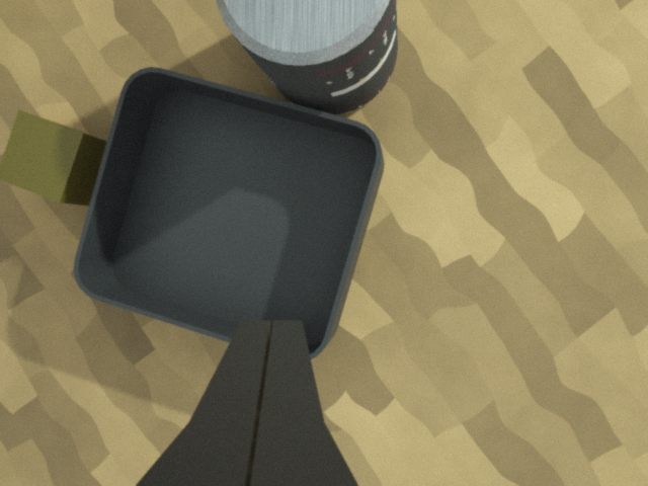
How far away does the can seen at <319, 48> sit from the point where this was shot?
roughly 0.253 m

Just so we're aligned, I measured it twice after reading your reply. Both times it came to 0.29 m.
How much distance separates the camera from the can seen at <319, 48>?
0.29 m

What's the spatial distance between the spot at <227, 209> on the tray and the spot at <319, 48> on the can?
roughly 0.16 m

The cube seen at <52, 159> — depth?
roughly 0.393 m

